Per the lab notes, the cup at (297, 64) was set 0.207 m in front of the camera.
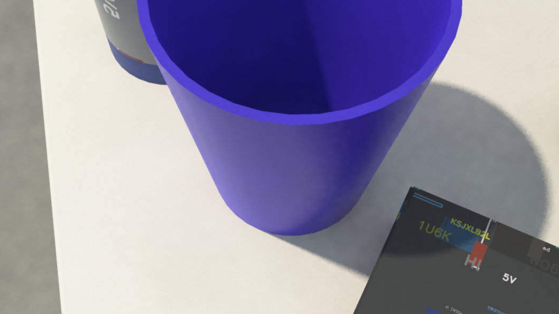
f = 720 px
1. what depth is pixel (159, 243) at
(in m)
0.201 meters
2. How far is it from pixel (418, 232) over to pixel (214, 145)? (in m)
0.057 meters
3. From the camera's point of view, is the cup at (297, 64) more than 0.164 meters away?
yes
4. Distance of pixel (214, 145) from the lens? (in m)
0.154 meters
